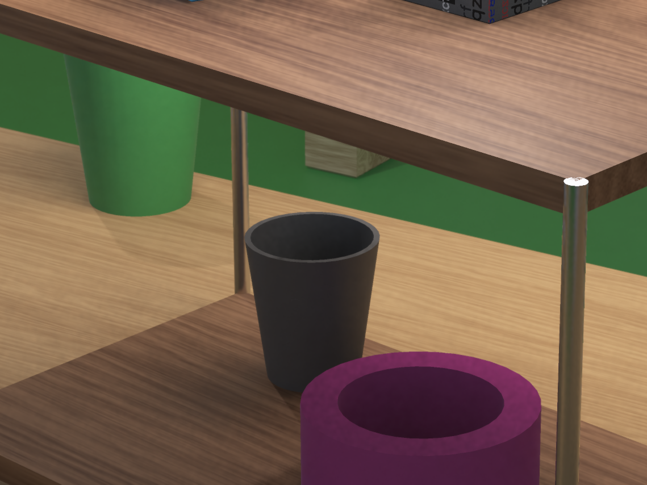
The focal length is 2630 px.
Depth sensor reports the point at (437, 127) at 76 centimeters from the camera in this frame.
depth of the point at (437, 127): 76 centimeters
